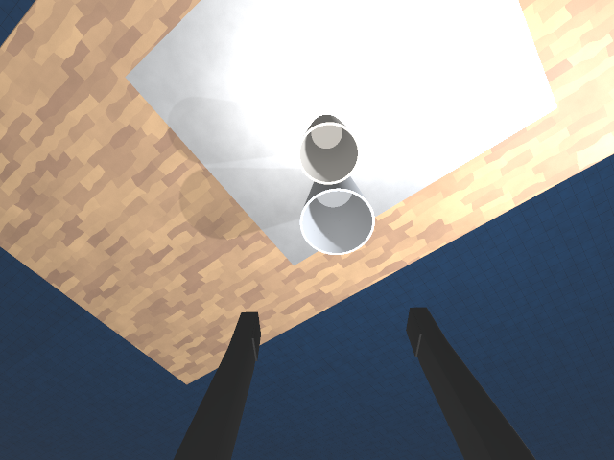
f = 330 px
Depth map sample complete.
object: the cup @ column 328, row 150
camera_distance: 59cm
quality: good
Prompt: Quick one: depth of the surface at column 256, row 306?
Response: 78.9cm

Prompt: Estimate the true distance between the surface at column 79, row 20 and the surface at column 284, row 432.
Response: 326.6cm

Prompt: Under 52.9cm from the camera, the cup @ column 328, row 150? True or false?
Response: false

